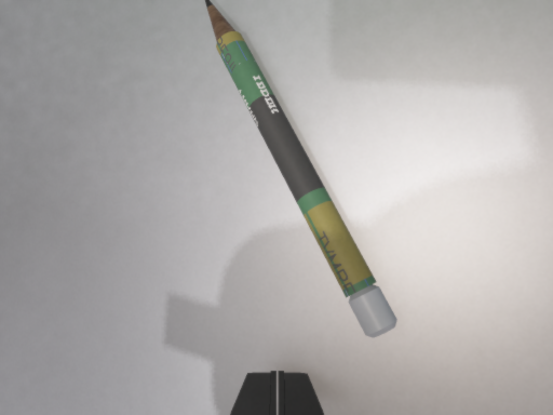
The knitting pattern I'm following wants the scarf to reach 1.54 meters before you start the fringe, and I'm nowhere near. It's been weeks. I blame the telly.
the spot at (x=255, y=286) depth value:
0.1 meters
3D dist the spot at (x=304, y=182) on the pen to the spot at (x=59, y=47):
0.1 meters
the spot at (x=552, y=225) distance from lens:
0.08 meters
